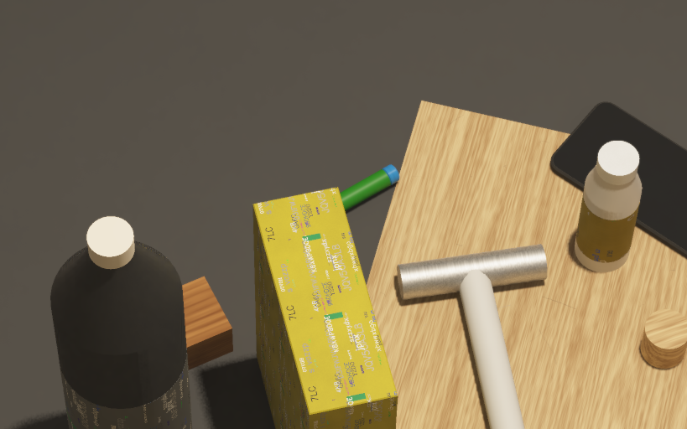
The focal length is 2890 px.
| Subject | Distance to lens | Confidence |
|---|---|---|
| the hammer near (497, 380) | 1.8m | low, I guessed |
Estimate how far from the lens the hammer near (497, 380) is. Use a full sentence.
Relative to the camera, the hammer near (497, 380) sits at a depth of 2.12m.
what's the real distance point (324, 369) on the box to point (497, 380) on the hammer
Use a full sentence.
A straight line from point (324, 369) on the box to point (497, 380) on the hammer would be 0.25m long.
